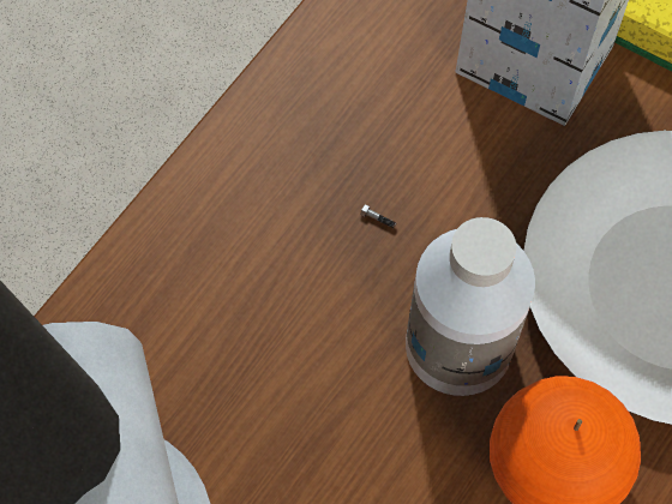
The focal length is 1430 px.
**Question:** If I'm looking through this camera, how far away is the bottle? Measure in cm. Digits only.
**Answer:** 67.9

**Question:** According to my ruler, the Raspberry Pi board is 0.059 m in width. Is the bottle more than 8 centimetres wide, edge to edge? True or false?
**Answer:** false

